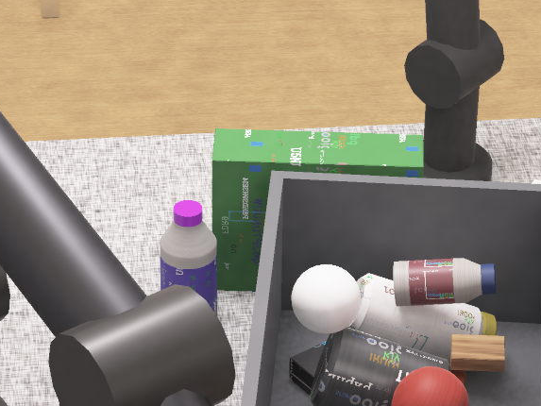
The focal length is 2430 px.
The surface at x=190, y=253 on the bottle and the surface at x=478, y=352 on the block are 0.32 m apart.
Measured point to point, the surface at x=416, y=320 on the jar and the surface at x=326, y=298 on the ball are 0.15 m apart.
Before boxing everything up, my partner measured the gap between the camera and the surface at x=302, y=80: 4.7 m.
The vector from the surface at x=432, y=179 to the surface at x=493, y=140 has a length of 0.41 m.
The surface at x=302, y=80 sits 4.7 m from the camera.
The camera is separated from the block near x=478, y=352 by 2.48 m.
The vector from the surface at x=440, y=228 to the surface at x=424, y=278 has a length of 0.12 m.
